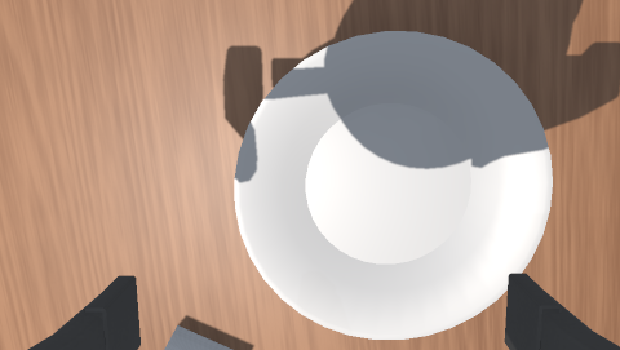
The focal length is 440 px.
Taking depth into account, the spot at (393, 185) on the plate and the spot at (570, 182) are 8.9 cm apart.
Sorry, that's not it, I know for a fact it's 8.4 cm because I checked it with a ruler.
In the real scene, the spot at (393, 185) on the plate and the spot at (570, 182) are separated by 8.4 cm, point to point.
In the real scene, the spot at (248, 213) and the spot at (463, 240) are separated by 9.9 cm, point to point.
